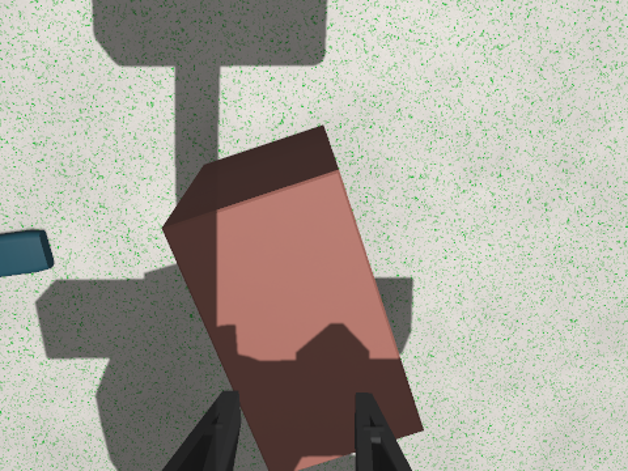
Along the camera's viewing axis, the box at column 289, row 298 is 7.9 in out.
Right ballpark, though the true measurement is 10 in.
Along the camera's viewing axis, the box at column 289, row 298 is 10 in out.
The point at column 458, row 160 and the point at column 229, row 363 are 7.4 in apart.
